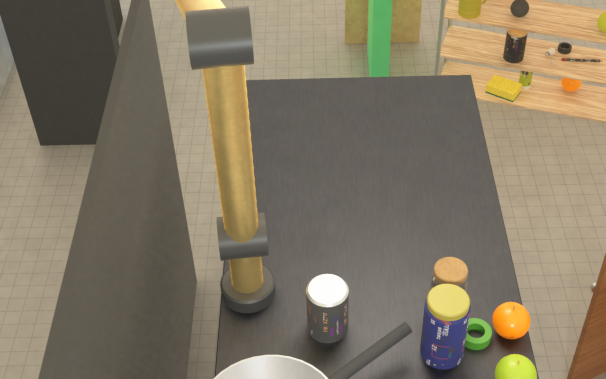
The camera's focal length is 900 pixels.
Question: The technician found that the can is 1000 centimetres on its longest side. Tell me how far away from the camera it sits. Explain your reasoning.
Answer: 1000 centimetres can't be right, so I'll go by the picture.
Physical size ~ 12.5 cm
Edges: (327, 274), (327, 342)
Size in pixels = 342 - 274 = 68 px
Distance from the camera = focal length * physical size / size in pixels = 900 * 12.5 / 68 = 165.4 cm
